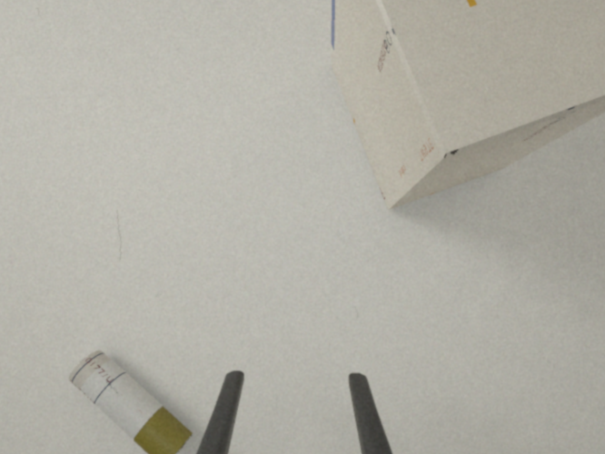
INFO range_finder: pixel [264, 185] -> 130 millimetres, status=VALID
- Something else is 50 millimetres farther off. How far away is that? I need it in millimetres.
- 180 millimetres
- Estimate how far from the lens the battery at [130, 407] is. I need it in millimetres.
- 114 millimetres
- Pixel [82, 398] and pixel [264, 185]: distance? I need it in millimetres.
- 101 millimetres
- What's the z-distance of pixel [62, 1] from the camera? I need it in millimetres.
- 145 millimetres
